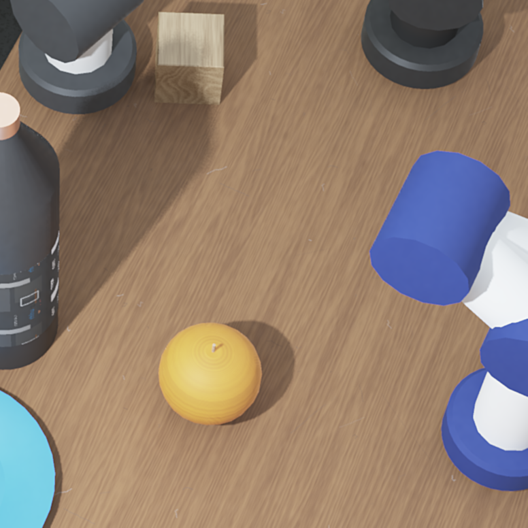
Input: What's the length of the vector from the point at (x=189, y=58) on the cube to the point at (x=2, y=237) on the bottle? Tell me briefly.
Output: About 1.2 feet, straight-line.
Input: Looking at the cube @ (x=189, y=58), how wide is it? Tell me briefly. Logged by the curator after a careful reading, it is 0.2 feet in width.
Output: 0.2 feet wide.
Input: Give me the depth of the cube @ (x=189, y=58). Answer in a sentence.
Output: The camera is 6.3 feet from the cube @ (x=189, y=58).
